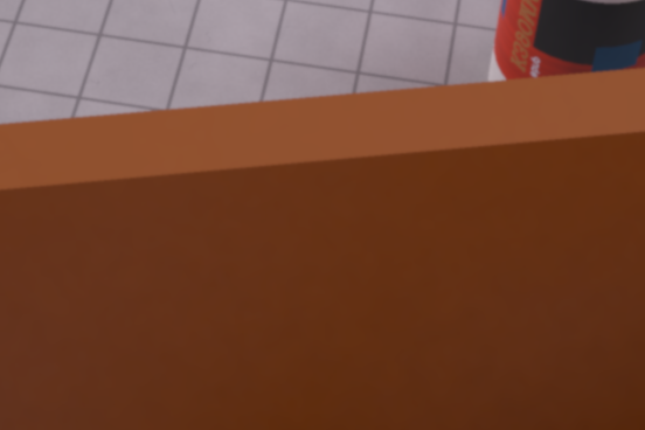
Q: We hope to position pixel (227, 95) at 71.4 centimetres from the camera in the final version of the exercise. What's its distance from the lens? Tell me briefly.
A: Depth: 58.1 centimetres.
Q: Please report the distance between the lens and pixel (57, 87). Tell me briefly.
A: I'd estimate 58 centimetres.
